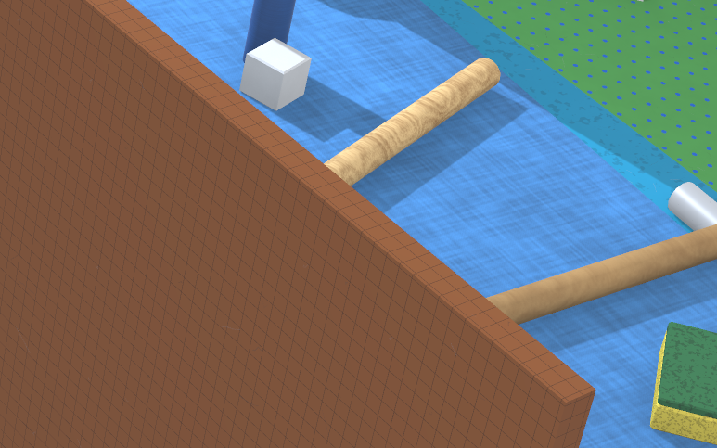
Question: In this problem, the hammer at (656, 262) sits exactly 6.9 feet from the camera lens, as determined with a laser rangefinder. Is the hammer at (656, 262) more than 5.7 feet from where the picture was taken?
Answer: Yes

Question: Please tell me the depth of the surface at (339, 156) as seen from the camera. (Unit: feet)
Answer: 7

